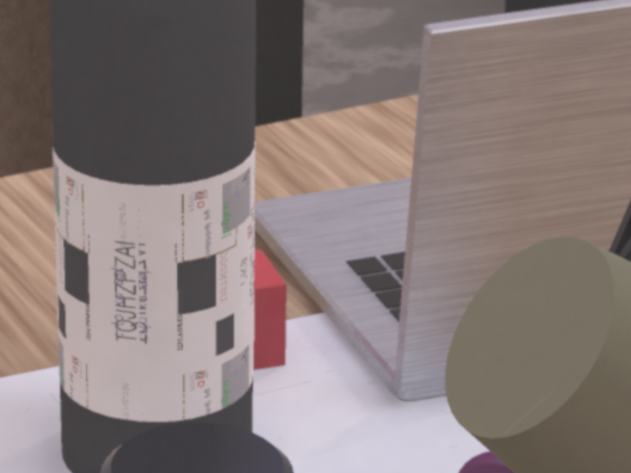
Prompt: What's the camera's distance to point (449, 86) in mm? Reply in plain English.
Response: Point (449, 86) sits about 1263 millimetres away.

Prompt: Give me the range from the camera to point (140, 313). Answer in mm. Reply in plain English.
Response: Looks like 1228 millimetres.

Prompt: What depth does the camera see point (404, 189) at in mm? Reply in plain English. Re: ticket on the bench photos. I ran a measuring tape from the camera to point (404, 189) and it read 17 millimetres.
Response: About 1536 millimetres, going by the photo. Is 17 millimetres a typo?

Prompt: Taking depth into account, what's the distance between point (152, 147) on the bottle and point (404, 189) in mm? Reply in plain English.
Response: The distance is about 362 millimetres.

